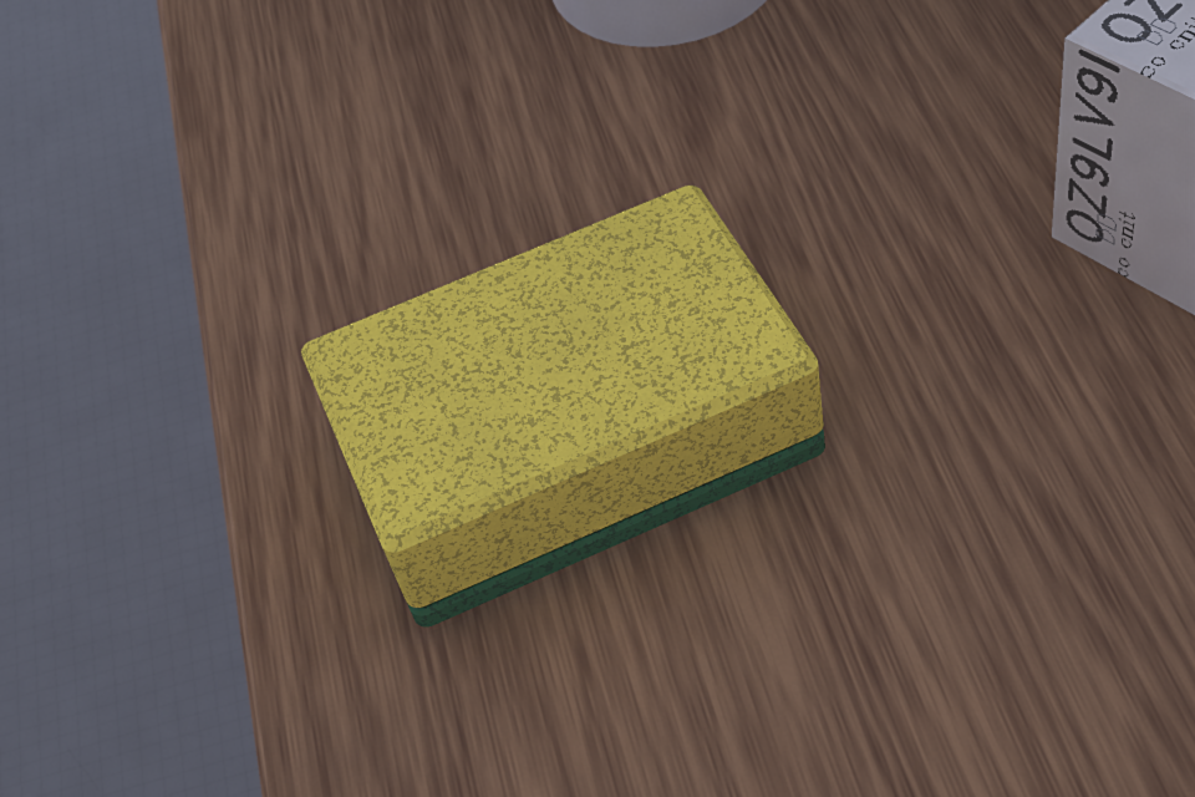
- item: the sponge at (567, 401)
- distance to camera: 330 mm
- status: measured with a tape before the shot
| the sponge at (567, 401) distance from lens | 330 mm |
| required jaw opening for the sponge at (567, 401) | 61 mm |
